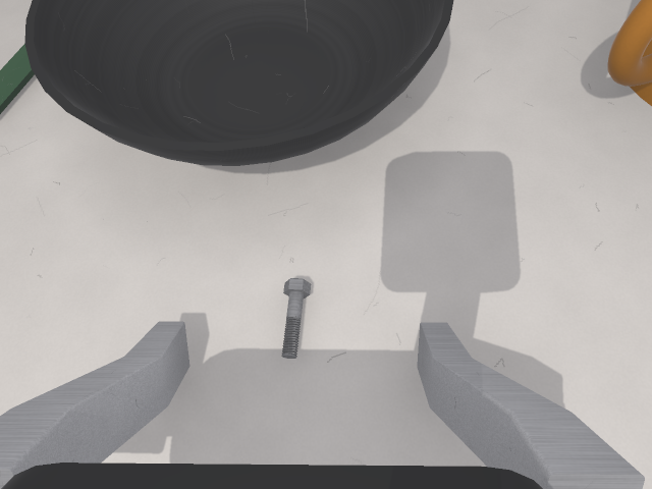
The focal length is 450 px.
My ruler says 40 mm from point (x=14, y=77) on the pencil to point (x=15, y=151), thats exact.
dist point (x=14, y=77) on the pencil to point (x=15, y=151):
40 mm
